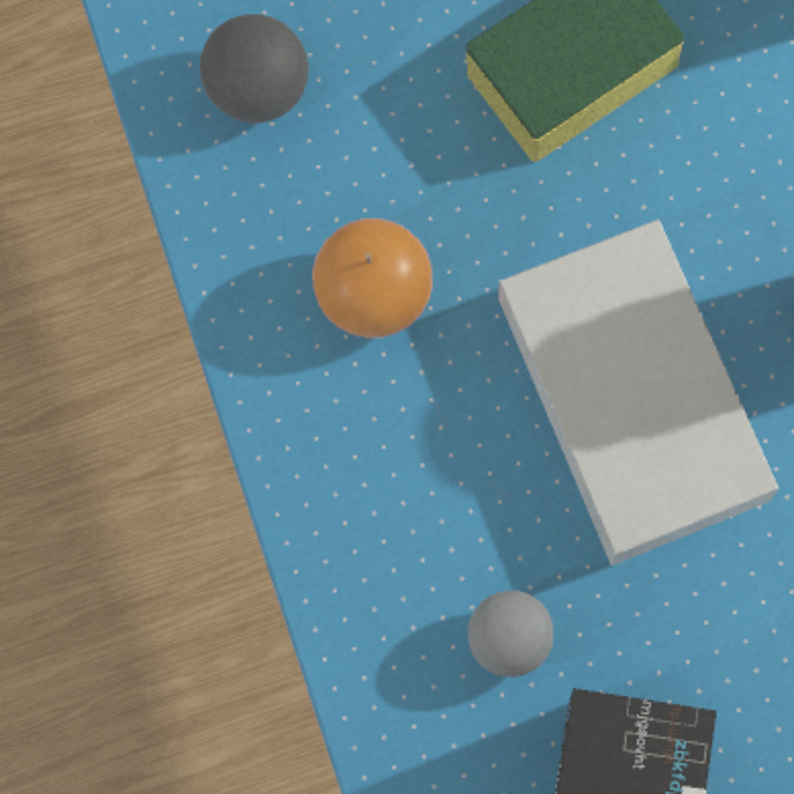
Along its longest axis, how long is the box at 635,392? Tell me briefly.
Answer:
Around 6.1 inches long.
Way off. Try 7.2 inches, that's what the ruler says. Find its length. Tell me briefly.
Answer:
7.2 inches.
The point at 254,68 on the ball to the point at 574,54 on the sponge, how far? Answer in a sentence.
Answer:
I get 7.7 inches.
